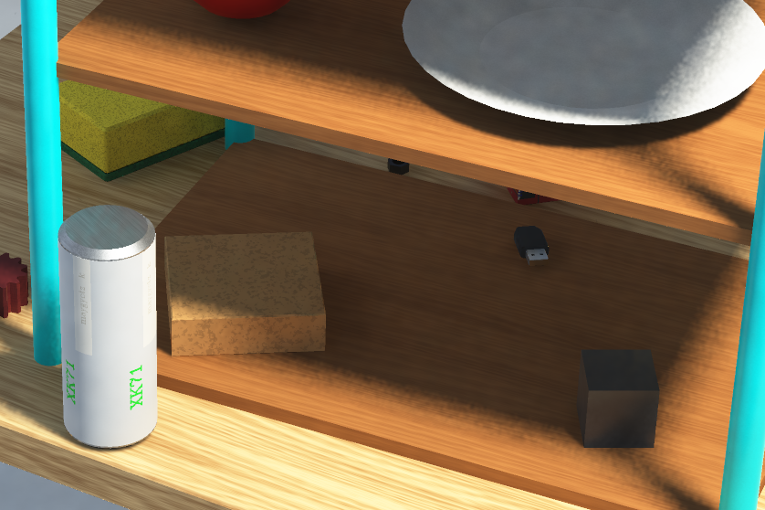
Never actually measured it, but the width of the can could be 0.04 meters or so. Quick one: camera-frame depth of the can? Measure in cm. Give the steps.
Physical size ~ 5.2 cm
Opposite edges: (61, 328), (155, 325)
Size in pixels = sqrt((155 - 61)**2 + (328 - 325)**2) = 94 px
Focal length ~ 2800 px
Distance from the camera = focal length * physical size / size in pixels = 2800 * 5.2 / 94 = 154.9 cm
